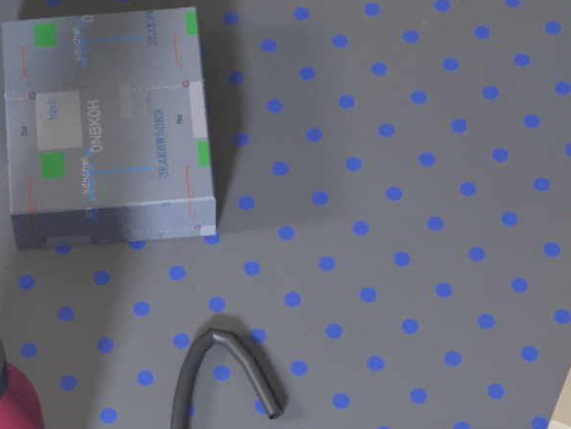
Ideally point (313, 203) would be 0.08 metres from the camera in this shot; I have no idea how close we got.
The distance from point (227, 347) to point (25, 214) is 0.09 metres.
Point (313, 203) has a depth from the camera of 0.86 metres.
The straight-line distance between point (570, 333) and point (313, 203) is 0.11 metres.
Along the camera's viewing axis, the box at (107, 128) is 0.84 metres out.
